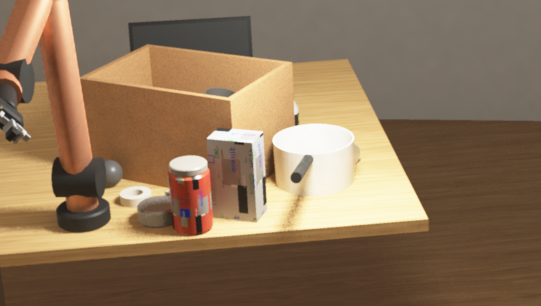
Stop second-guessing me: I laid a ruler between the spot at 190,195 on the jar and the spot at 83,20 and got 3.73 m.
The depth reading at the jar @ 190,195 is 2.88 m.
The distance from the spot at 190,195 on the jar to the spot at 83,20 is 3.73 m.
